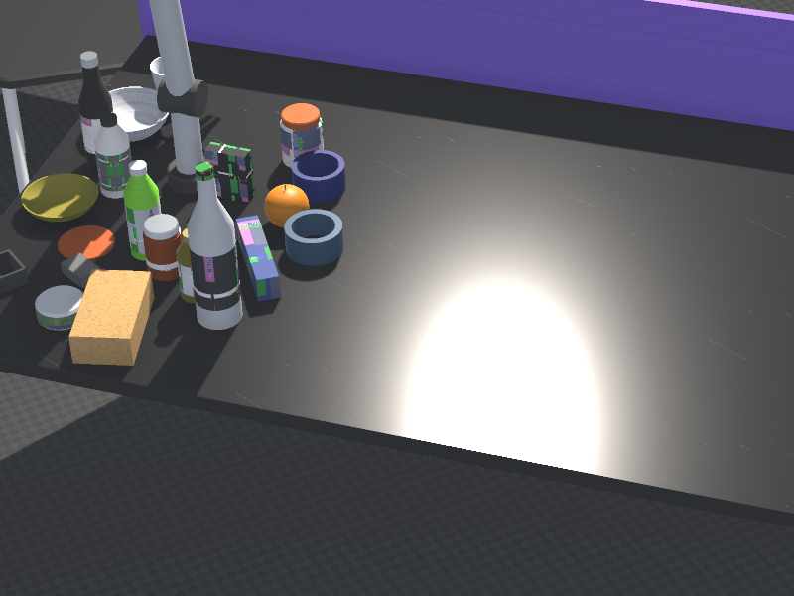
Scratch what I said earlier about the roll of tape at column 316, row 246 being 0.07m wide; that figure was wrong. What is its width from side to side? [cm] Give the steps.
Depth ≈ 375.6 cm
Endpoints: (285, 239), (342, 235)
Apparent span = √((342 - 285)² + (239 - 235)²) = 57 px
Focal length ≈ 2200 px
Physical span = depth · apparent span / focal length = 375.6 · 57 / 2200 = 9.7 cm
